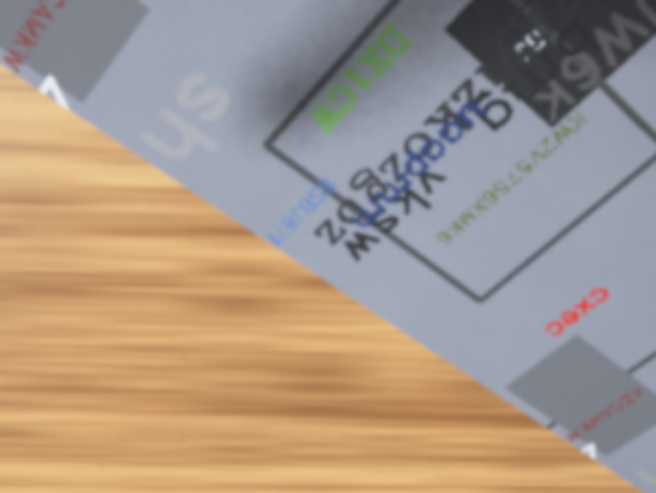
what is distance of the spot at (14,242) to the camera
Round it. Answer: 19 cm.
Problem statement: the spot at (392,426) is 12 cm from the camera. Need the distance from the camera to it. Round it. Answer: 12 cm.
